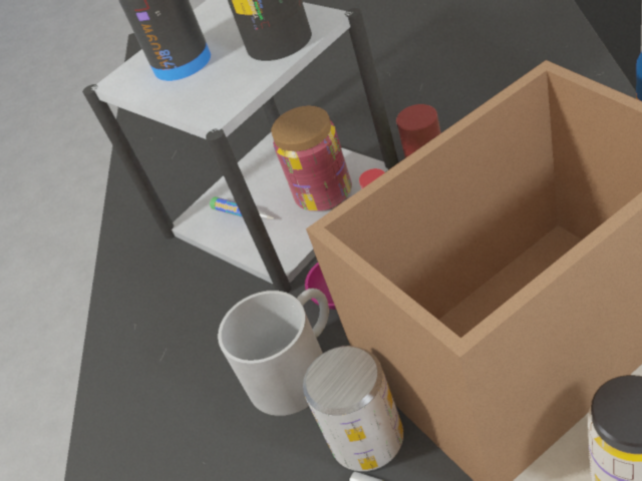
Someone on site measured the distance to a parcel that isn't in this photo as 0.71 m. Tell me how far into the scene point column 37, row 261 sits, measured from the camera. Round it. 2.46 m
